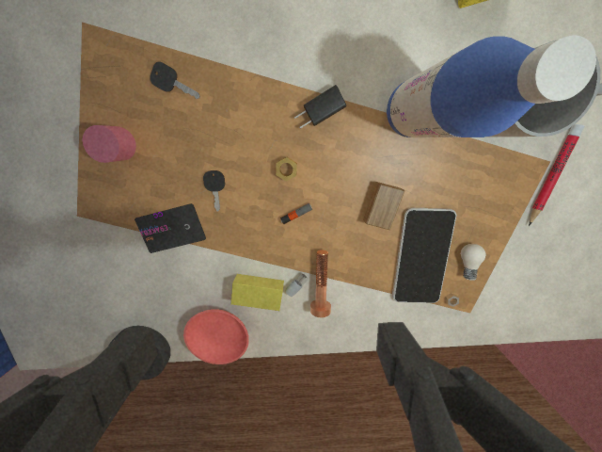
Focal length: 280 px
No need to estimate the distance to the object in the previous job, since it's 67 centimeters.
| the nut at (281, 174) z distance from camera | 34.8 centimeters. |
